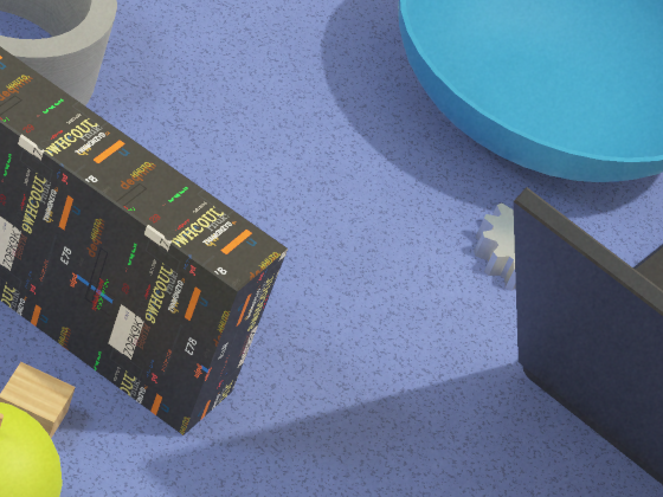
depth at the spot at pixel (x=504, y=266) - 116 cm
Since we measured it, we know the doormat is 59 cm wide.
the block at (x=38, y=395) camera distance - 101 cm
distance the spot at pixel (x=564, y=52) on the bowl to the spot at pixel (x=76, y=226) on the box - 38 cm
